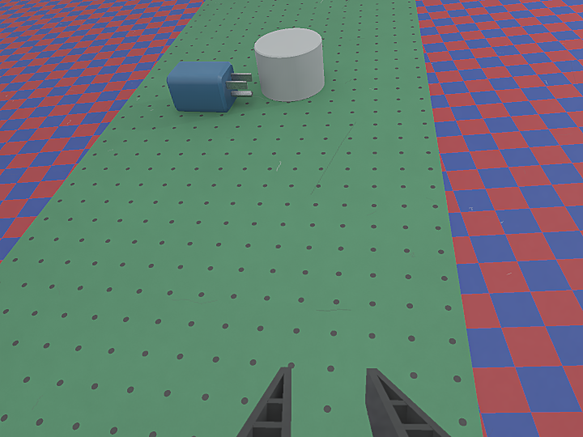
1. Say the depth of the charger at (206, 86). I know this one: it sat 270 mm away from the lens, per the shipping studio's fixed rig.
No need to estimate: it's 270 mm.
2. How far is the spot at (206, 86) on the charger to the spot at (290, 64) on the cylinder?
Straight line: 53 mm.
